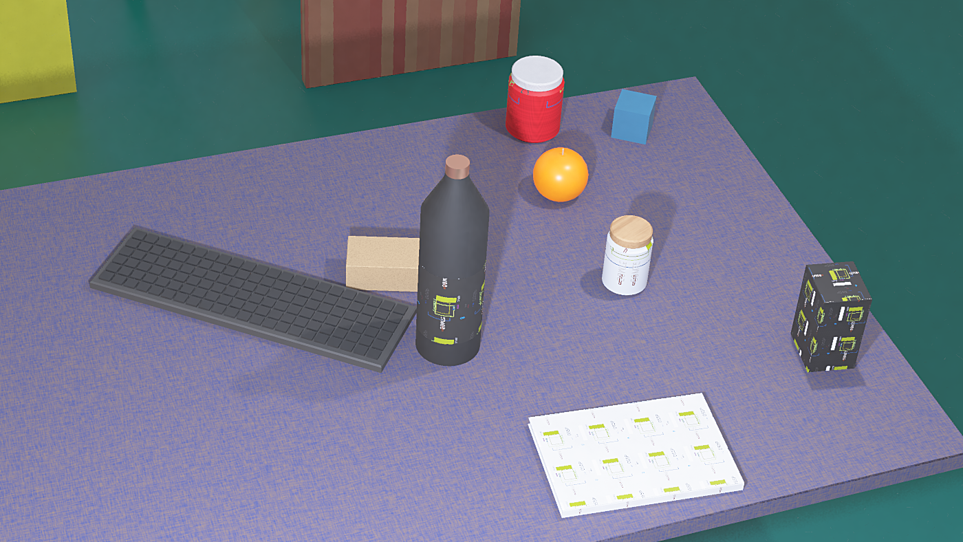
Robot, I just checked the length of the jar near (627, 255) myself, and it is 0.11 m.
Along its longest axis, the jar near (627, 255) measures 0.11 m.
